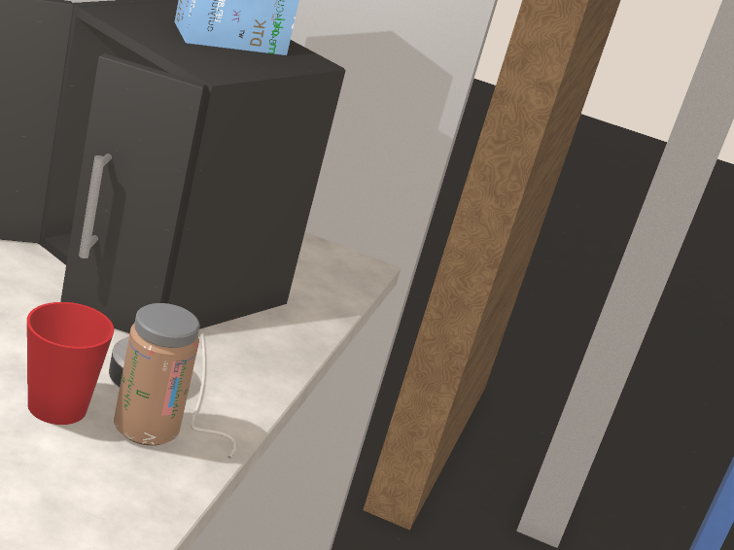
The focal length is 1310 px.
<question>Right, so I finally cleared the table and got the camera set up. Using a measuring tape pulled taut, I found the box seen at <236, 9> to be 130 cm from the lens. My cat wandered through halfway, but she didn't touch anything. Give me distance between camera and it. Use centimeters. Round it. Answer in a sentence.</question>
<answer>The distance between the lens and the box seen at <236, 9> is 130 cm.</answer>
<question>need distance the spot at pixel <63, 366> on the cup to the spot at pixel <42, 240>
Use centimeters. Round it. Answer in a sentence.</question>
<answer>The vector from the spot at pixel <63, 366> on the cup to the spot at pixel <42, 240> has a length of 35 cm.</answer>
